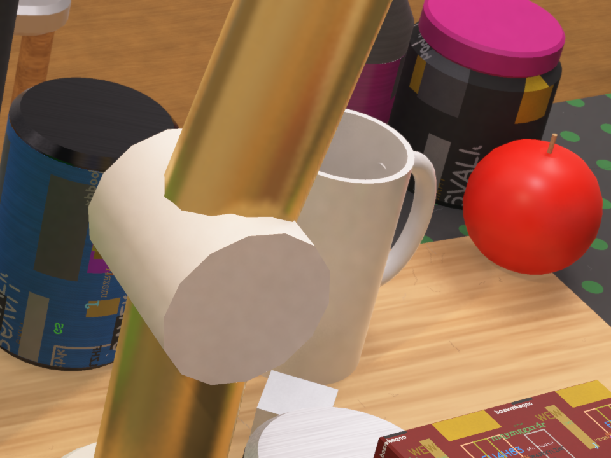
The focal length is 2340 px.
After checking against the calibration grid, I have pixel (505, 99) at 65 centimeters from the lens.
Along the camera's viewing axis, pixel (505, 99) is 65 centimeters out.
